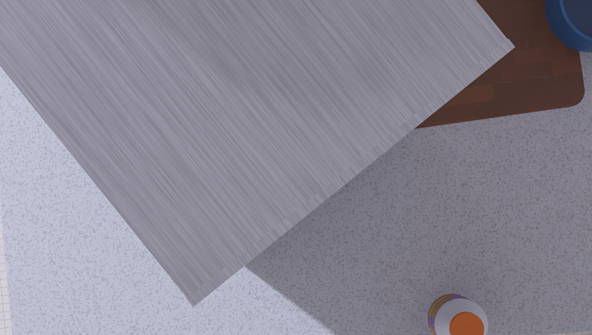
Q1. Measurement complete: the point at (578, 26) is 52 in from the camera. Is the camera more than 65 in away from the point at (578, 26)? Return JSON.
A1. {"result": false}

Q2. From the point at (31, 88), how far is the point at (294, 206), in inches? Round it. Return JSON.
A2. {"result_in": 6}

